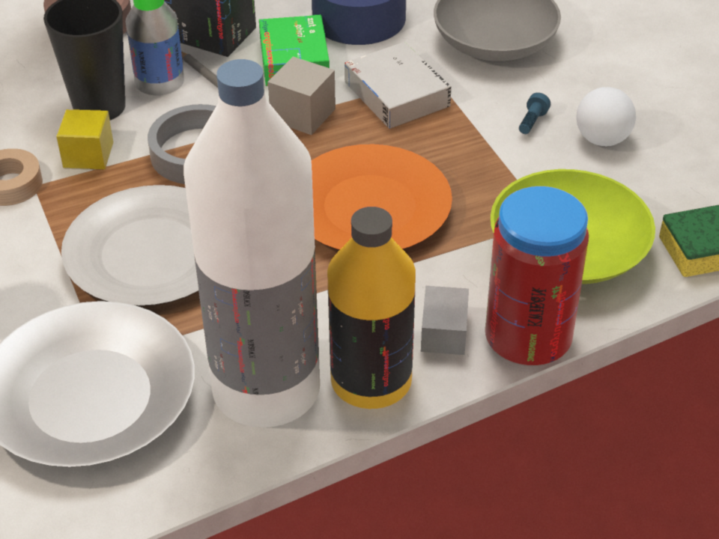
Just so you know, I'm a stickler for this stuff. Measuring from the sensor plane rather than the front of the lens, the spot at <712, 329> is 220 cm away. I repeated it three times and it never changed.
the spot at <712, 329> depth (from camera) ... 220 cm
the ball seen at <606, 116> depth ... 125.8 cm
